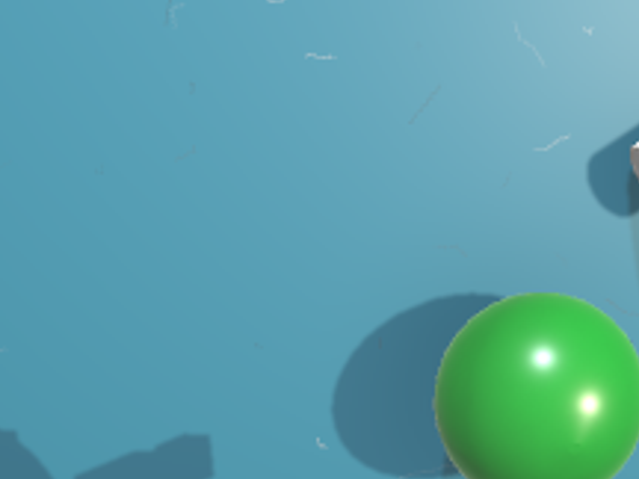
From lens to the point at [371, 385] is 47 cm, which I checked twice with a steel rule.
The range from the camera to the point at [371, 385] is 47 cm.
